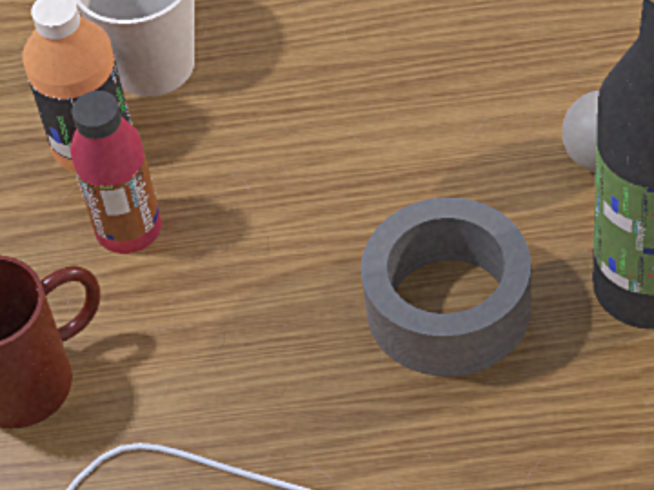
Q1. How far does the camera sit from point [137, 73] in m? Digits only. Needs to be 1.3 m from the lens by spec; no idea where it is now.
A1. 1.5

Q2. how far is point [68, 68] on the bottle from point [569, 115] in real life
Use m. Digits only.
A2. 0.3

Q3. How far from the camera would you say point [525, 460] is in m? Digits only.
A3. 1.3

